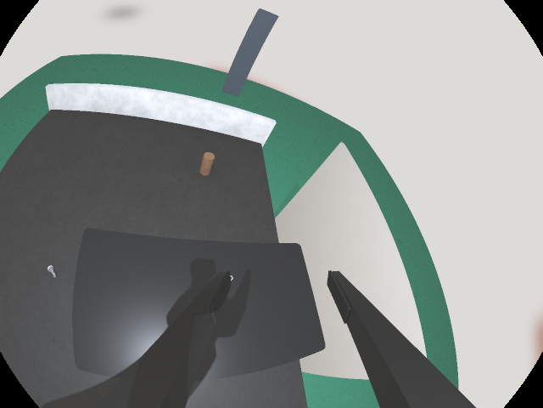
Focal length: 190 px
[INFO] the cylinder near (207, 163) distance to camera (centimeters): 45.4
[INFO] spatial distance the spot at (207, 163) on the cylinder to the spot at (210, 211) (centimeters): 12
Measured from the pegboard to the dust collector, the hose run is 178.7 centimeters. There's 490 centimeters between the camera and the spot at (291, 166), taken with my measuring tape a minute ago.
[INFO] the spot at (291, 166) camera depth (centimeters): 490
